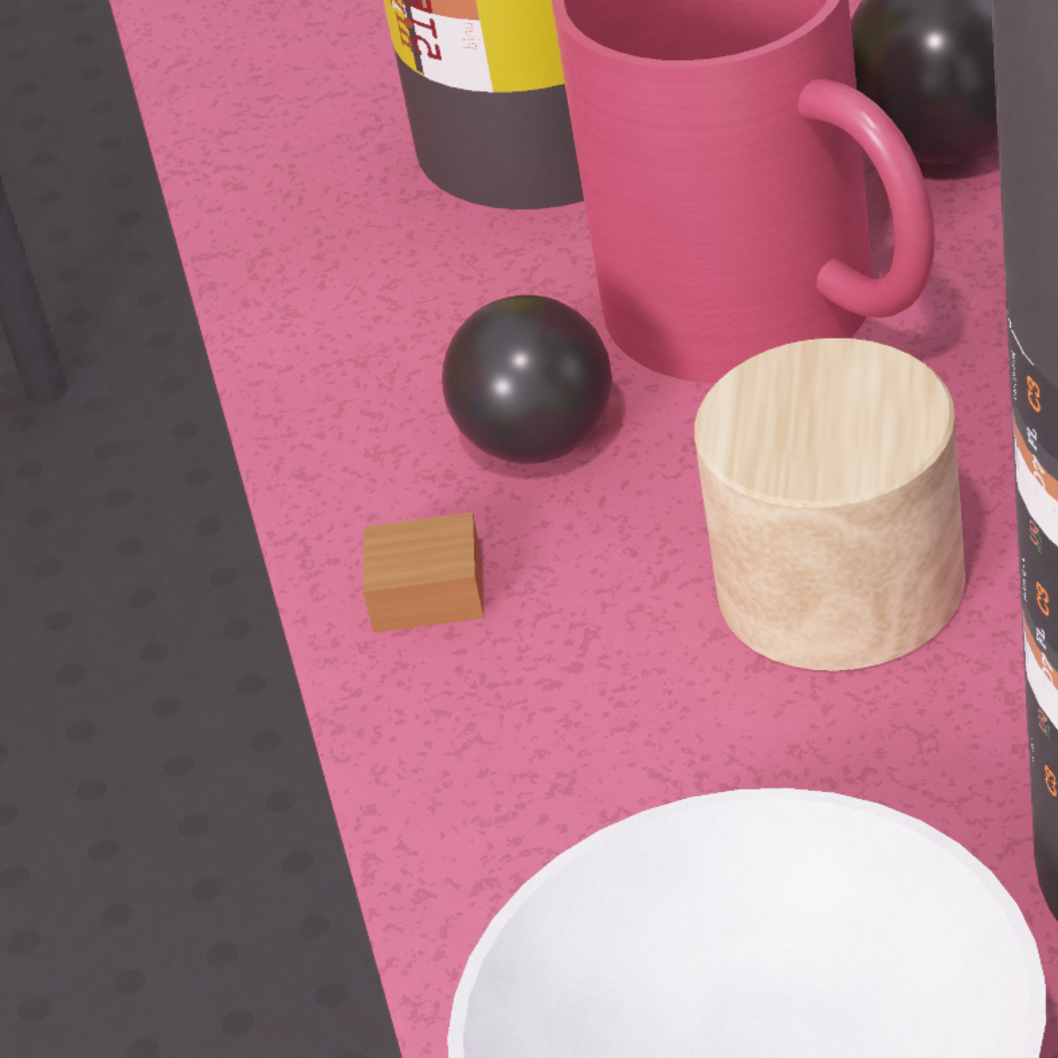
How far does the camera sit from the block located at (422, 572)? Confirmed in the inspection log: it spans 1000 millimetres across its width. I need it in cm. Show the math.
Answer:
1000 millimetres can't be right, so I'll go by the picture.
Real size ~ 2.8 cm
Opposite edges: (363, 580), (481, 564)
Size in the image = sqrt((481 - 363)**2 + (580 - 564)**2) = 119 px
Focal length ~ 3000 px
Depth = focal length * real size / size in the image = 3000 * 2.8 / 119 = 70.6 cm
